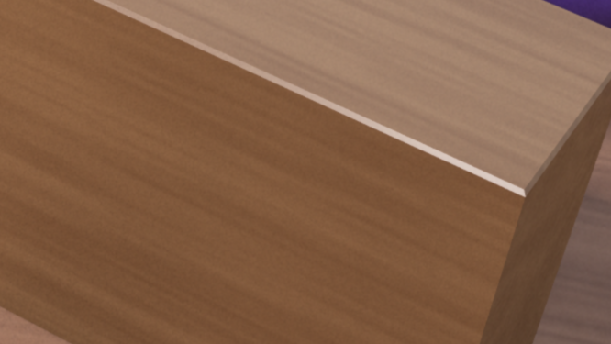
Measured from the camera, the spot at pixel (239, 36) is 0.223 m away.
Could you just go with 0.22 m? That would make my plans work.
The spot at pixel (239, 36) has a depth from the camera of 0.223 m.
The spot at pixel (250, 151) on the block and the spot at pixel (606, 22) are 0.159 m apart.
